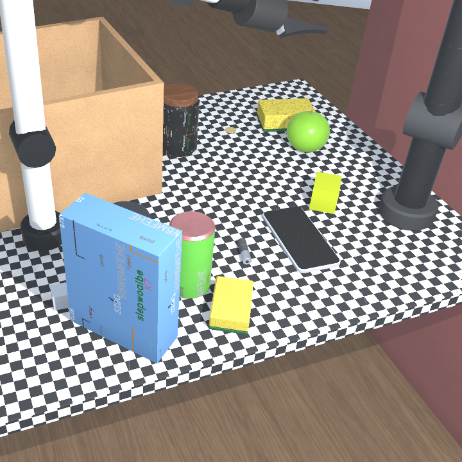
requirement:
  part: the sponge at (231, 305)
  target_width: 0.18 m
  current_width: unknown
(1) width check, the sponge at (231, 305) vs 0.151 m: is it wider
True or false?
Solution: False
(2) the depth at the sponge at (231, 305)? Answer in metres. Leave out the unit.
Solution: 0.916
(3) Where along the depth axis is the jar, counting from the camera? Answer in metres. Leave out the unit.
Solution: 1.201
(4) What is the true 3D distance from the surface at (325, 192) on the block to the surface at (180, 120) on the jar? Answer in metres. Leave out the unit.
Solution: 0.301
